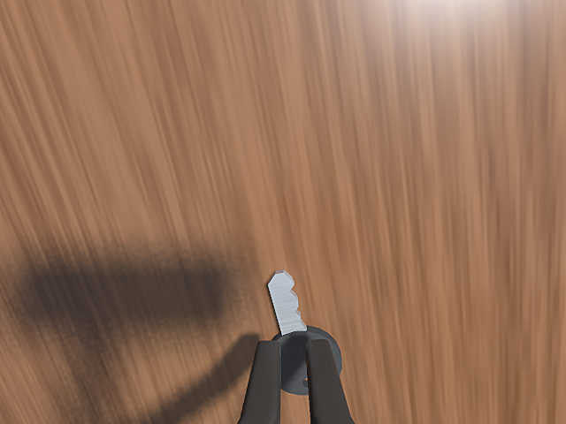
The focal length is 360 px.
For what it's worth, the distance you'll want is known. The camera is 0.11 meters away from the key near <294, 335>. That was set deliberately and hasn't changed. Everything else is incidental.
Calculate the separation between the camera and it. 0.11 meters
